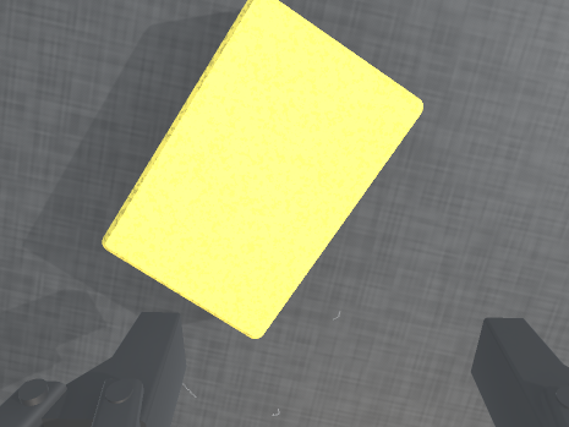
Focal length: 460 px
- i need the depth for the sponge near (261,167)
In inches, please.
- approx. 5.9 in
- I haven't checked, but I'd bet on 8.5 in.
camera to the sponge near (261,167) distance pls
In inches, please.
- approx. 5.9 in
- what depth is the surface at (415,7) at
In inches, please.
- approx. 6.4 in
